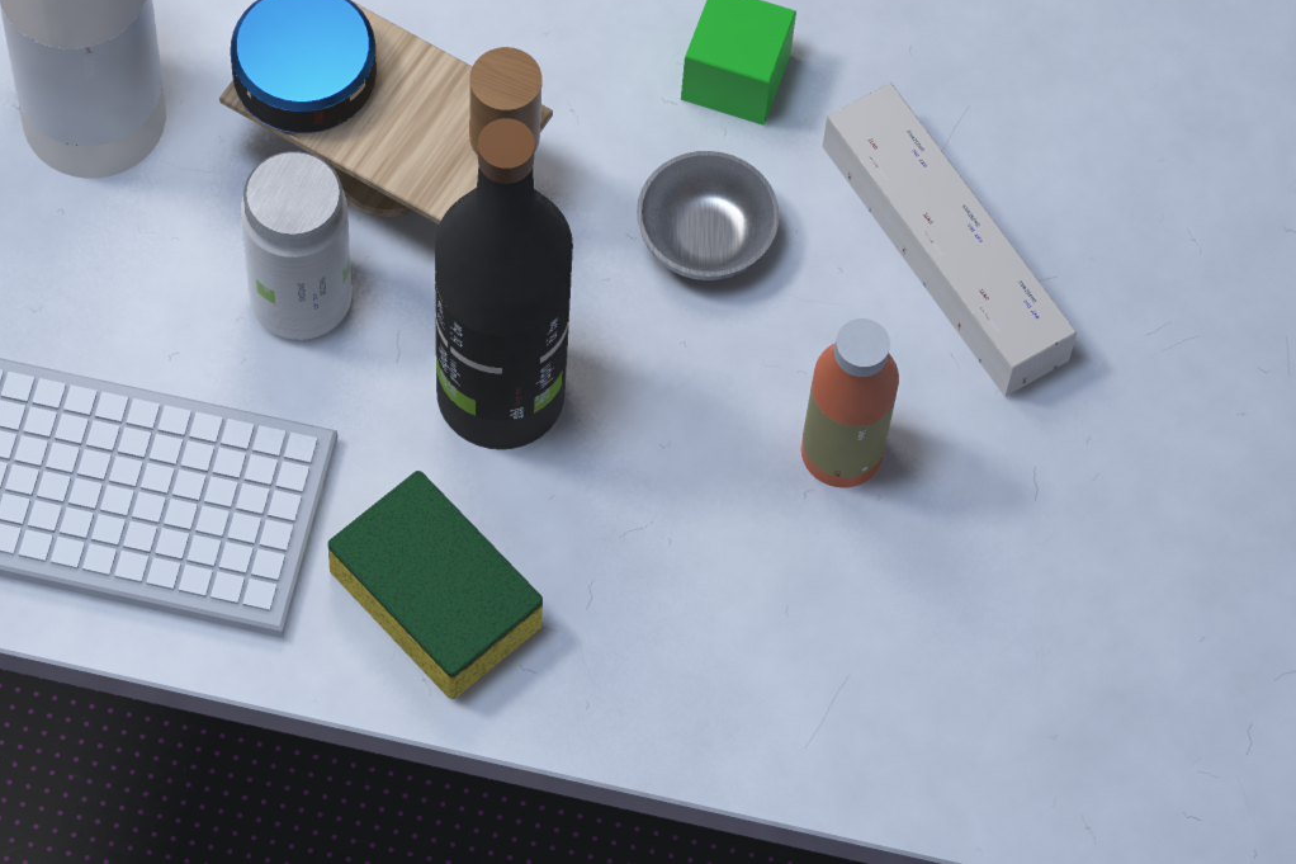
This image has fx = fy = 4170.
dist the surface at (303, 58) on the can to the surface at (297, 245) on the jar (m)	0.13
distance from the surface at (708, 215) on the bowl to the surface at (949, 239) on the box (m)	0.15
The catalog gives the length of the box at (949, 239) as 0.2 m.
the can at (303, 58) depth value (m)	2.42
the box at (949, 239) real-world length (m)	0.2
